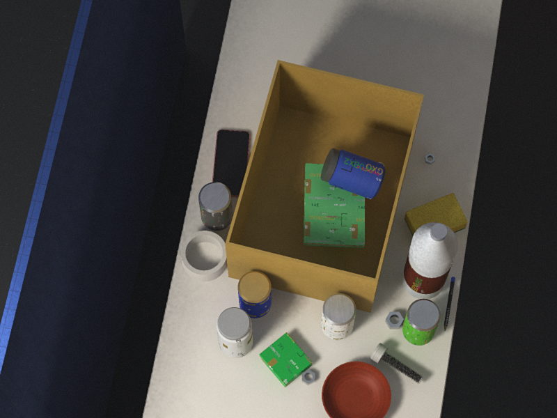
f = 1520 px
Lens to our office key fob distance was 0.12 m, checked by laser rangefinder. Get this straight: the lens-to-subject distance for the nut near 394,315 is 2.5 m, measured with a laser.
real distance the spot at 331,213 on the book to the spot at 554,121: 0.99 m
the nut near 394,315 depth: 2.5 m
